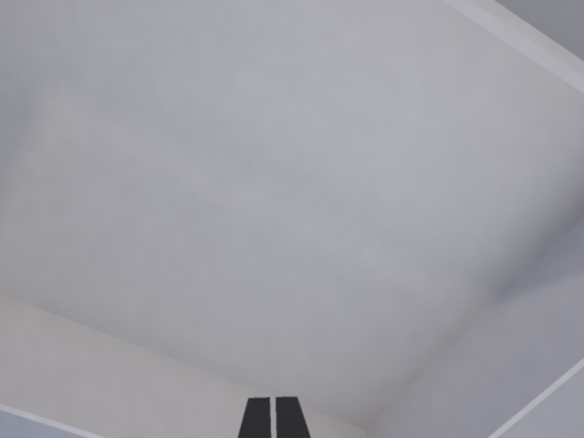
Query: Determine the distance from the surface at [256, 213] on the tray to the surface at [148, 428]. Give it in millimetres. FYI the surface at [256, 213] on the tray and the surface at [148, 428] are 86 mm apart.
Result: 86 mm
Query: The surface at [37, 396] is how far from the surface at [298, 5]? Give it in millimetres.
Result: 151 mm
